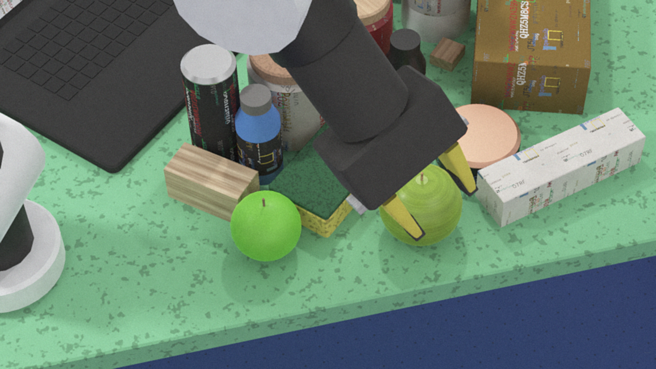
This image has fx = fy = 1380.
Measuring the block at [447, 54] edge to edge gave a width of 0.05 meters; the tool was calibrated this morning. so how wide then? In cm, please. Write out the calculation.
Actual size = 5.0 cm (given)
Answer: 5.0 cm
